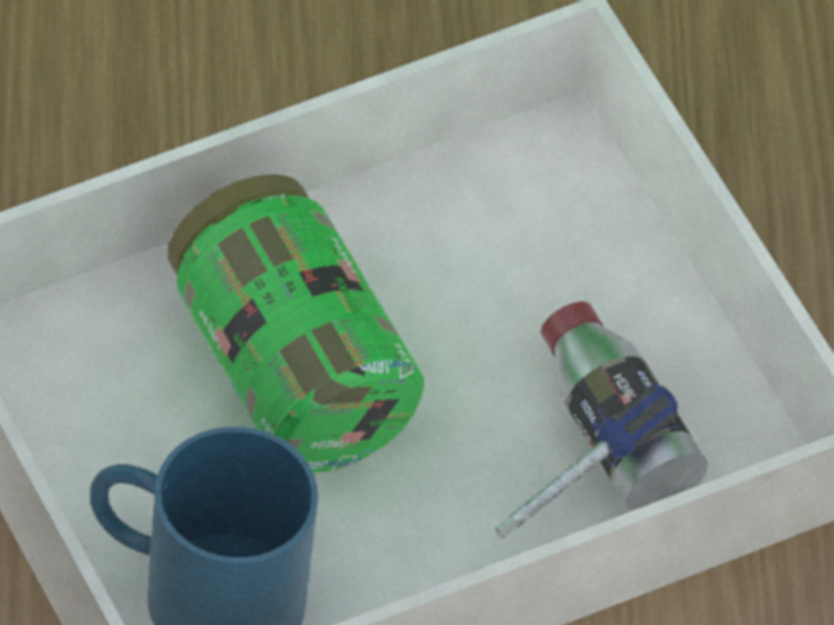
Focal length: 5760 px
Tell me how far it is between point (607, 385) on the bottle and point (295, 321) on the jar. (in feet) 0.5 ft
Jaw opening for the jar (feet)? 0.3 ft
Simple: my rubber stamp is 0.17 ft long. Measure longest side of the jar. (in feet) 0.5 ft
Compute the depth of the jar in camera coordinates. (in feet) 9.5 ft
